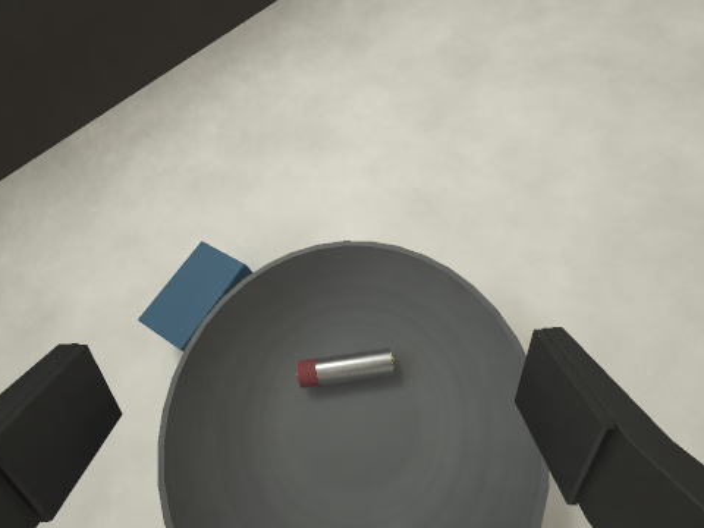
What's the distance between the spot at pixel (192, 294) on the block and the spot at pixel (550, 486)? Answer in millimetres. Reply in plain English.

From the spot at pixel (192, 294) on the block to the spot at pixel (550, 486) it is 203 millimeters.

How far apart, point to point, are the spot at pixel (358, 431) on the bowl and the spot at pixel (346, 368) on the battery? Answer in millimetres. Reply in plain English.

Measured point to point, the spot at pixel (358, 431) on the bowl and the spot at pixel (346, 368) on the battery are 33 millimeters apart.

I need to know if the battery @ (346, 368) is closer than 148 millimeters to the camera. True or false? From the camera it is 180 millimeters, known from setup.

False

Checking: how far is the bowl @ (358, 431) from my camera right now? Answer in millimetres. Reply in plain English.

The z-distance from the camera to the bowl @ (358, 431) is 180 millimeters.

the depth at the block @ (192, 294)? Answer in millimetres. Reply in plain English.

Measured from the camera, the block @ (192, 294) is 195 millimeters away.

